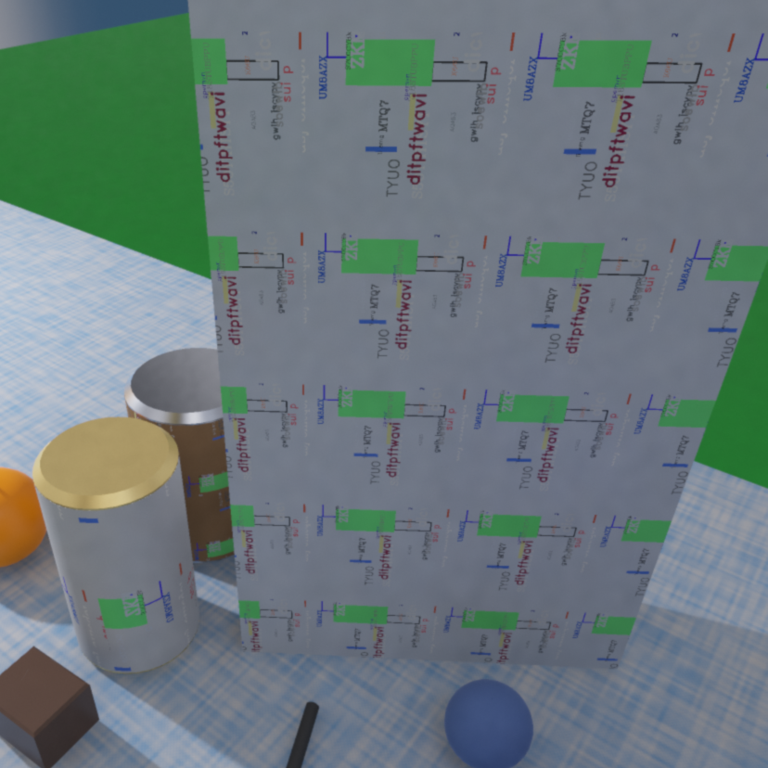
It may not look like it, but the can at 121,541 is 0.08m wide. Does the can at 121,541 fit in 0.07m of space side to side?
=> no
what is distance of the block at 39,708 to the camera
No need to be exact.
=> approx. 0.46m
